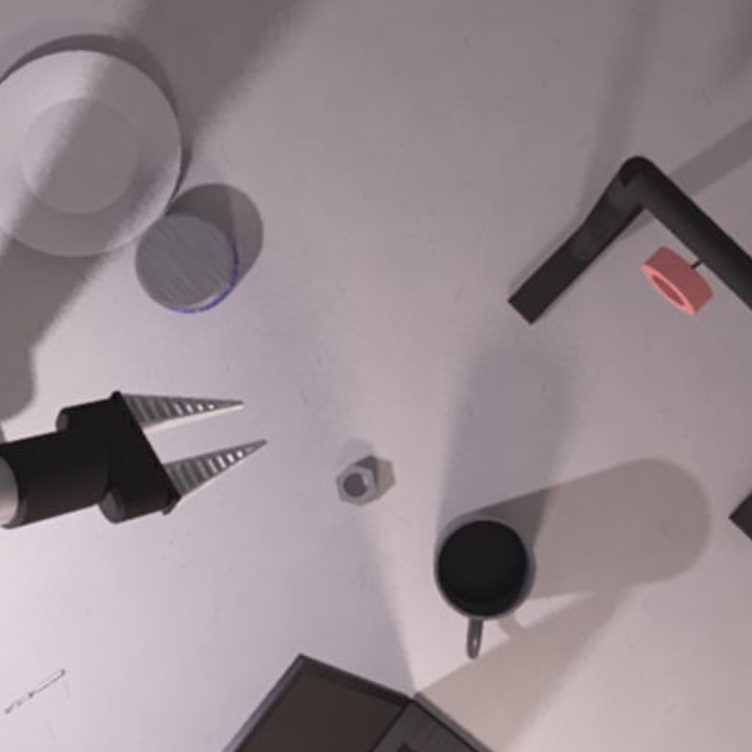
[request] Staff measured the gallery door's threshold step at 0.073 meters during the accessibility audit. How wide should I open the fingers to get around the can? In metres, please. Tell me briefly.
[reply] My estimate is 0.09 meters.
